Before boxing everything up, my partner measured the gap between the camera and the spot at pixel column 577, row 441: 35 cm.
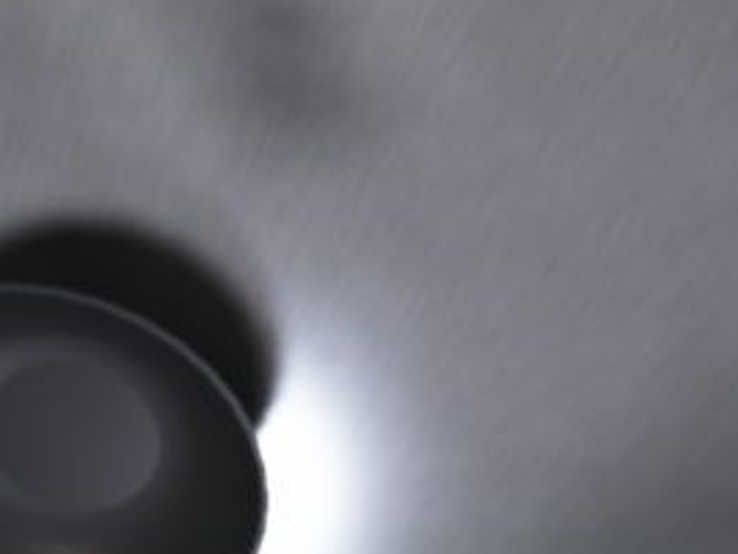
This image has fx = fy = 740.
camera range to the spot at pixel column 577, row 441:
35 cm.
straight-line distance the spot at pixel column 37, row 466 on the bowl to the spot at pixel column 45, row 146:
14.9 cm.
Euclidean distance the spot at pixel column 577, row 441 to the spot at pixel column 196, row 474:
17.7 cm.
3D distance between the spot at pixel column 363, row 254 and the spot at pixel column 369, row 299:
2 cm.
